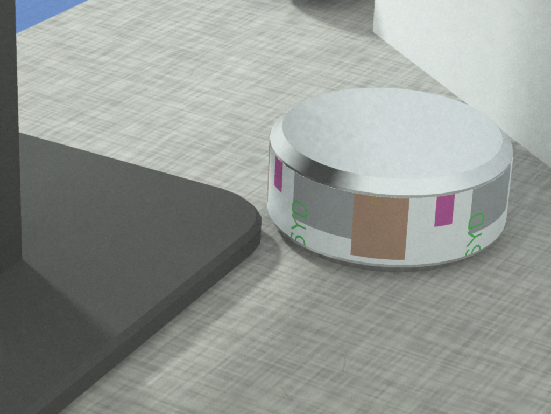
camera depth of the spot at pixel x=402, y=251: 60 cm
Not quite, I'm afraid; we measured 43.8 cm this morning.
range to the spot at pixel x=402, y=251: 43.8 cm
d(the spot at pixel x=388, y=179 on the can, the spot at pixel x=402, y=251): 1.9 cm
